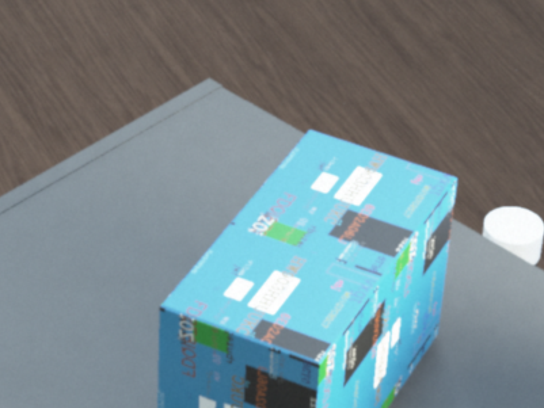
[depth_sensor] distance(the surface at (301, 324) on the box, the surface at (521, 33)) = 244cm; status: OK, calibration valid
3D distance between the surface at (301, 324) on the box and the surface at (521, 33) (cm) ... 244
